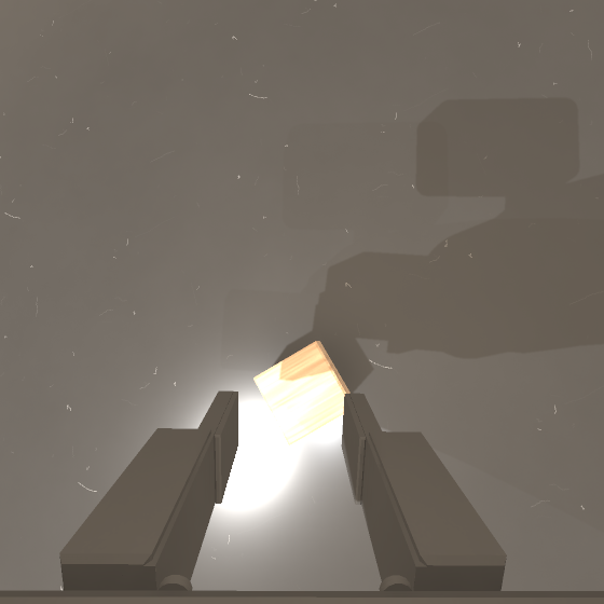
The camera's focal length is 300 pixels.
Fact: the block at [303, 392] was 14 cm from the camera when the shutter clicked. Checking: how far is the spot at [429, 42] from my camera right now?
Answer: 19.2 cm
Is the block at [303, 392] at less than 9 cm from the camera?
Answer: No
